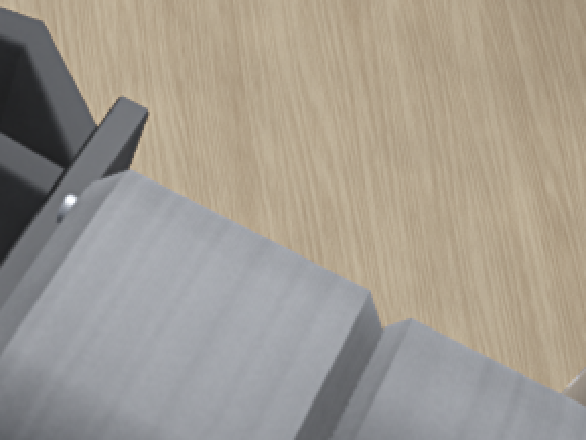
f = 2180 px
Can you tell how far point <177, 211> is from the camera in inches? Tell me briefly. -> The distance between the lens and point <177, 211> is 13.3 inches.
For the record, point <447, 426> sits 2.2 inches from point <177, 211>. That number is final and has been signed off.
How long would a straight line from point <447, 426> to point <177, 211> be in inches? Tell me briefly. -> A string stretched from point <447, 426> to point <177, 211> would measure 2.2 inches.
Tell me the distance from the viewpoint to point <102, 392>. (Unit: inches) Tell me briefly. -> The distance from the camera to point <102, 392> is 11.9 inches.
